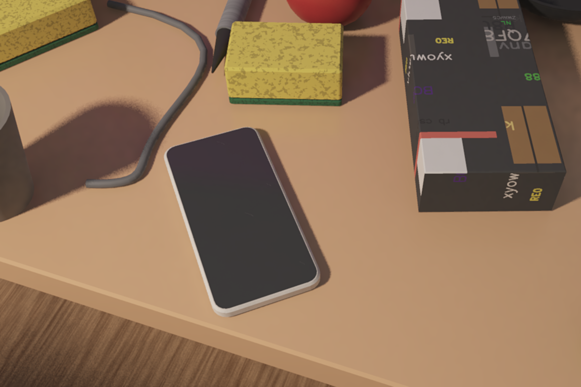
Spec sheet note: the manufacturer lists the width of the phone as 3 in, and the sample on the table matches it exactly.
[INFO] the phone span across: 3 in.
